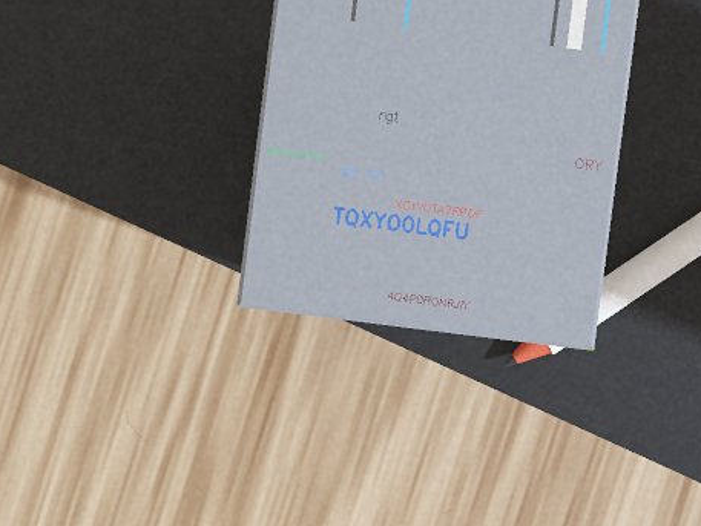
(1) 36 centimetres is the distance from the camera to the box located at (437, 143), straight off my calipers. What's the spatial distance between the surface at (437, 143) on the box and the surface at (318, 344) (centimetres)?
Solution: 24.1
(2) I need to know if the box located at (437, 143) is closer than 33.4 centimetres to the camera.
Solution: Nope.
